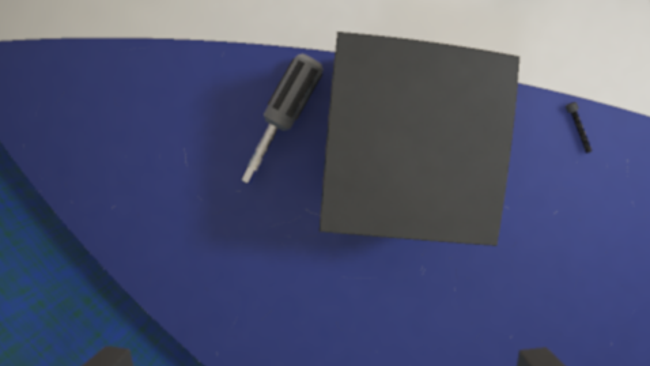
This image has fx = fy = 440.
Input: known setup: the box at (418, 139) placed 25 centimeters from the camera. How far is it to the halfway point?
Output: 12.5 centimeters
